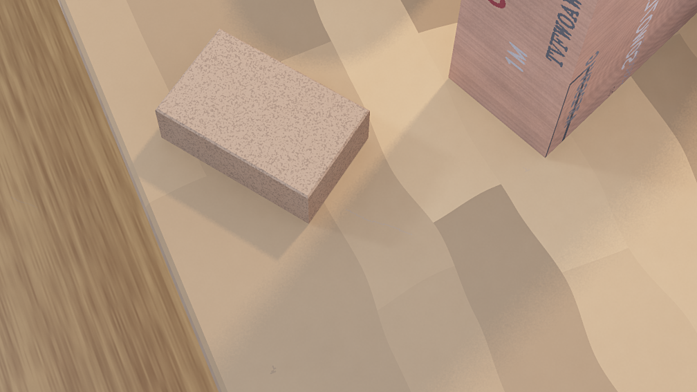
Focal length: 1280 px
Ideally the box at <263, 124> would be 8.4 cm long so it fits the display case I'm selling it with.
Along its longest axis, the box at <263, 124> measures 7.7 cm.
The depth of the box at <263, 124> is 51.1 cm.
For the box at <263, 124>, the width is 5.1 cm.
